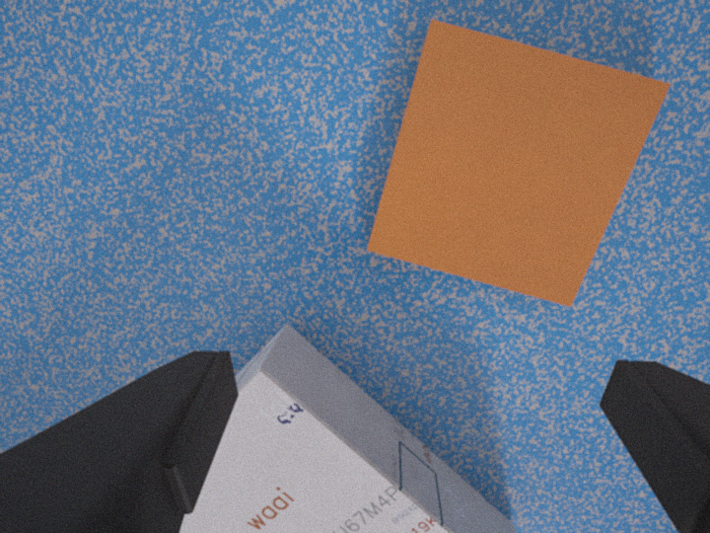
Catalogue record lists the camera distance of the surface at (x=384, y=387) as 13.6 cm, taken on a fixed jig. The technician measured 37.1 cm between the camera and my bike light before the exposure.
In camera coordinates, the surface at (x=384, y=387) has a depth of 13.6 cm.
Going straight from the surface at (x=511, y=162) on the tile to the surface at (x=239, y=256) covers 8.5 cm.
